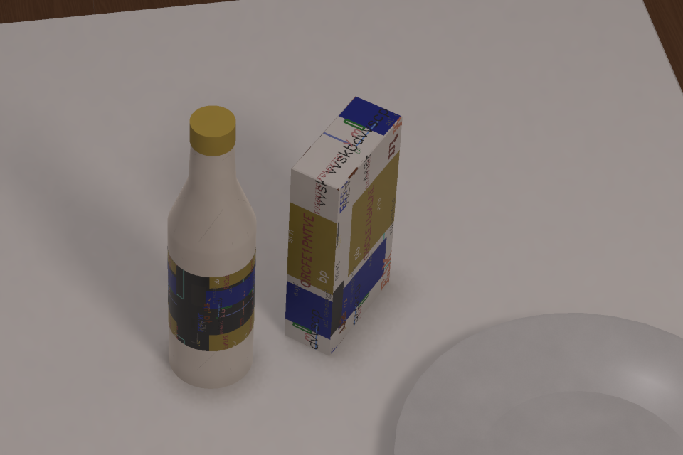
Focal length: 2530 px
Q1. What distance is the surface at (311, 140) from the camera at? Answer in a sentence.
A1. The scene depth at the surface at (311, 140) is 1.96 m.

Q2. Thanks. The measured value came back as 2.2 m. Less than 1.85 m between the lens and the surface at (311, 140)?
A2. no

